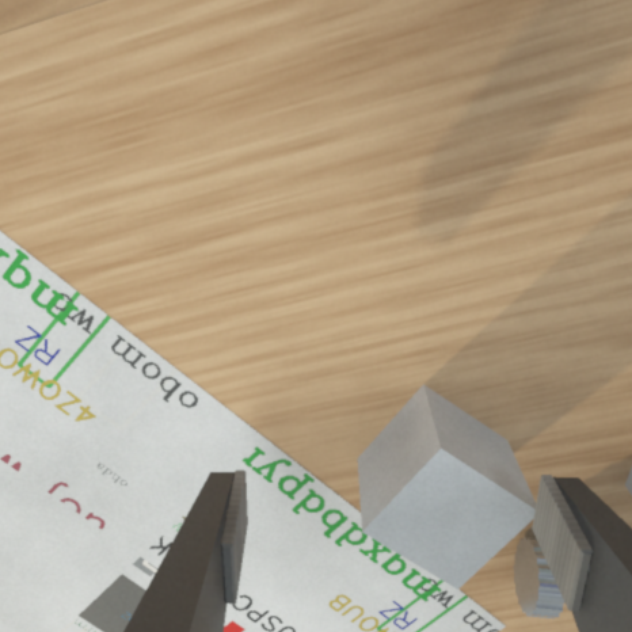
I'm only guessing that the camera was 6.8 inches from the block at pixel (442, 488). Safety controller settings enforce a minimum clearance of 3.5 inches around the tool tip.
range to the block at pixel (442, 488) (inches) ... 5.4
